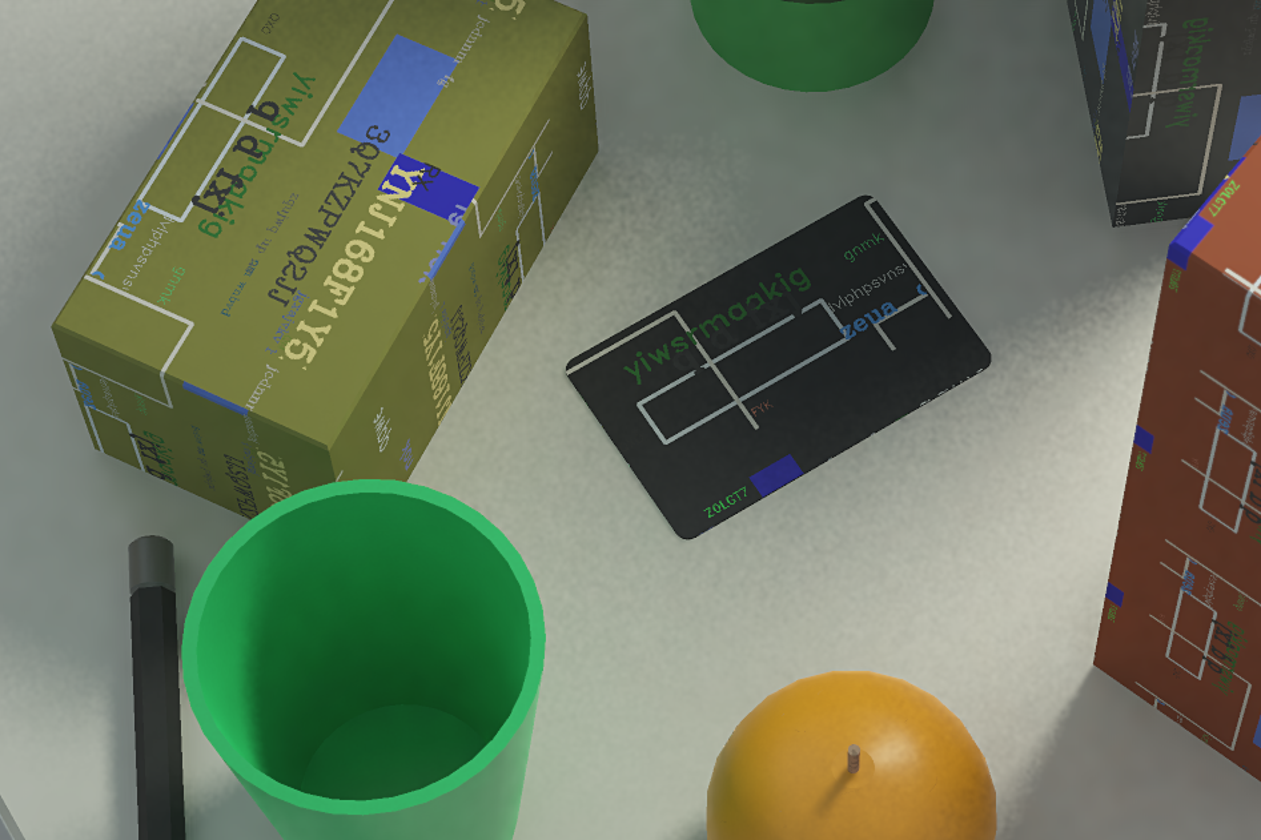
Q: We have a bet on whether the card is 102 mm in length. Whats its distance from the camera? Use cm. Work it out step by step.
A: Real size: about 8.6 cm
Opposite edges: (622, 455), (932, 275)
Apparent size = sqrt((932 - 622)^2 + (455 - 275)^2) = 358 px
Focal length: about 4000 px
Depth = focal length * real size / apparent size = 4000 * 8.6 / 358 = 96.1 cm
